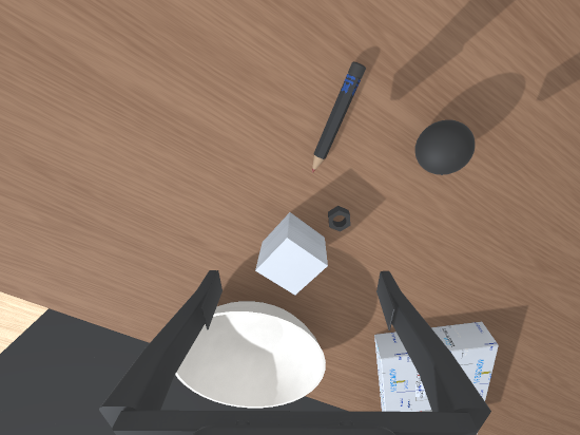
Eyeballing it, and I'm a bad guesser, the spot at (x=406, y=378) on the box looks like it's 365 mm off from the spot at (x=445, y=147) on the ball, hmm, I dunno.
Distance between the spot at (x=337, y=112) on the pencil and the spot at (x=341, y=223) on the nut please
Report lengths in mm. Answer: 99 mm
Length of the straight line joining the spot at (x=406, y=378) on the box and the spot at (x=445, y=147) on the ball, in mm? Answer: 276 mm
